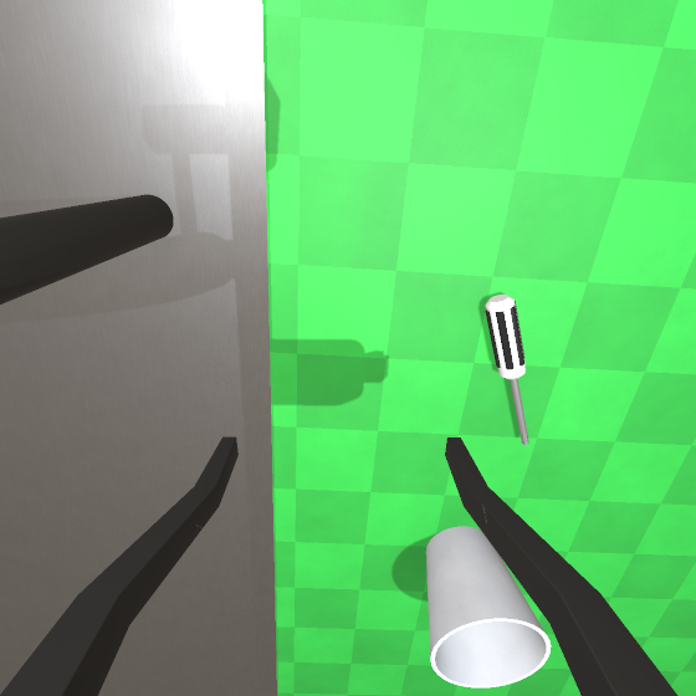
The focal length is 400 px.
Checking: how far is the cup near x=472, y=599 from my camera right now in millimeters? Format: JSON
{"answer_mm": 263}
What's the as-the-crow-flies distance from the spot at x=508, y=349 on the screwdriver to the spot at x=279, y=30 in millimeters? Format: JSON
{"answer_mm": 205}
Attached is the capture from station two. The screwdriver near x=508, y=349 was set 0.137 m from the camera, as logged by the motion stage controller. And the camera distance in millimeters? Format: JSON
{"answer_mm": 137}
